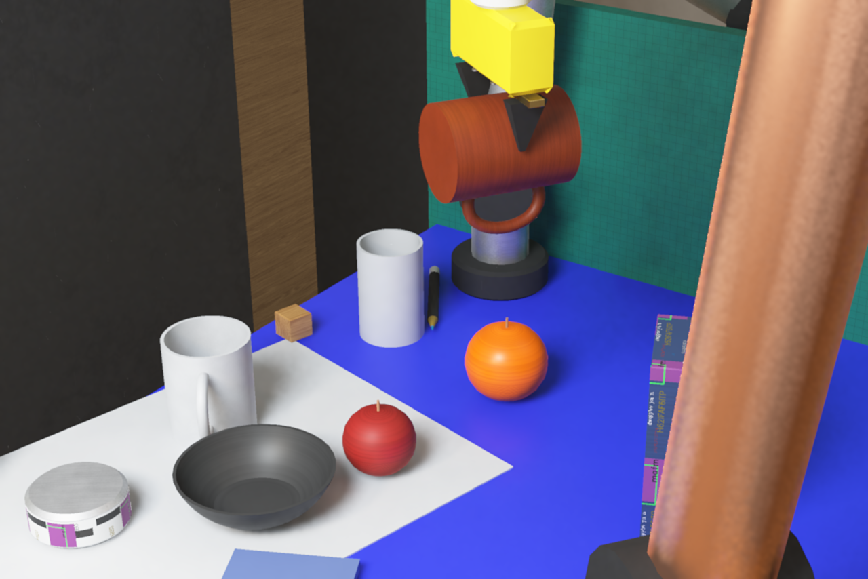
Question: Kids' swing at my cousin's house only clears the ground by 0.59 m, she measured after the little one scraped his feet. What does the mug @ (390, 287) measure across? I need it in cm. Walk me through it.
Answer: Depth ≈ 150.6 cm
Opposite edges: (358, 289), (423, 287)
Size in pixels = √((423 − 358)² + (289 − 287)²) = 65 px
Focal length ≈ 1480 px
Physical size = depth × size in pixels / focal length = 150.6 × 65 / 1480 = 6.6 cm
